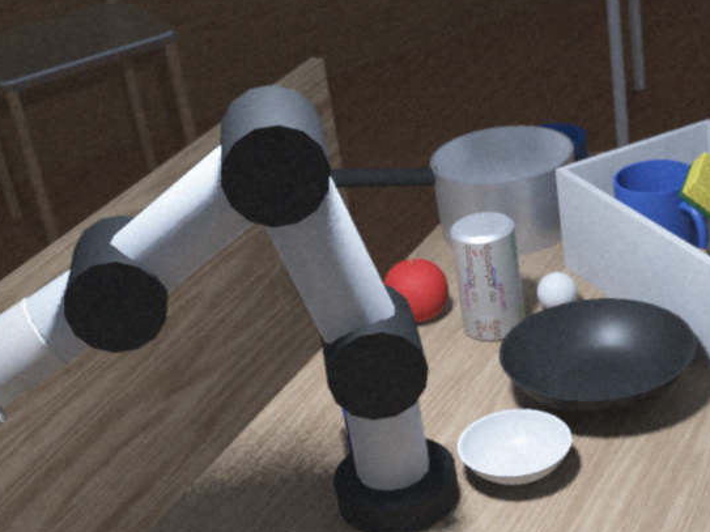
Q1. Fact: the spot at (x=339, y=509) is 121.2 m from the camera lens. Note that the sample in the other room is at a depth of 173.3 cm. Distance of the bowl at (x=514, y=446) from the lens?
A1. 126.3 cm

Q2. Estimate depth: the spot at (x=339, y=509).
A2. That 121.2 m doesn't fit this picture. I'd estimate 121.2 cm.

